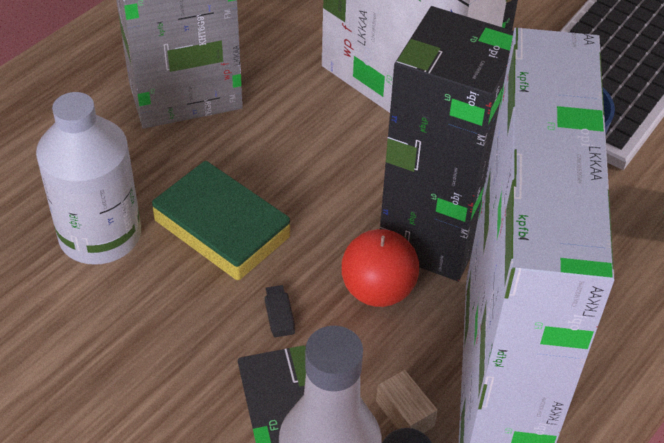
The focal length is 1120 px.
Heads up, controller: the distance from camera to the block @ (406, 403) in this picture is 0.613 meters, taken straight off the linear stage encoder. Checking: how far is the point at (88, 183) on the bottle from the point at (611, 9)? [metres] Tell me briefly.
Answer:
Straight line: 0.432 m.
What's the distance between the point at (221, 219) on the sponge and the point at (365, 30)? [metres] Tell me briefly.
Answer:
I get 0.167 m.
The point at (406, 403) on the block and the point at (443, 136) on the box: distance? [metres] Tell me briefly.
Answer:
It comes to 0.147 m.
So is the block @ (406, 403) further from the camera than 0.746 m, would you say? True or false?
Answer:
False.
